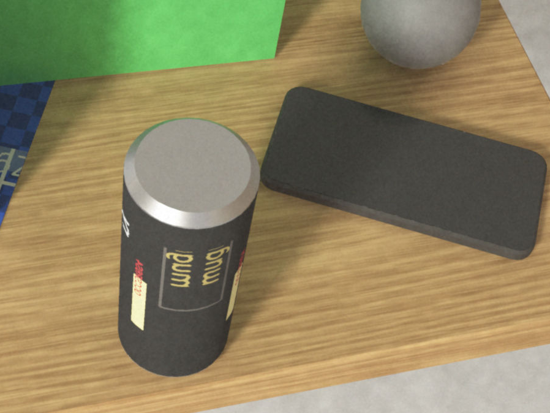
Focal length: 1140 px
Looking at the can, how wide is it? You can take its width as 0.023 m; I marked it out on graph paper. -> 0.023 m
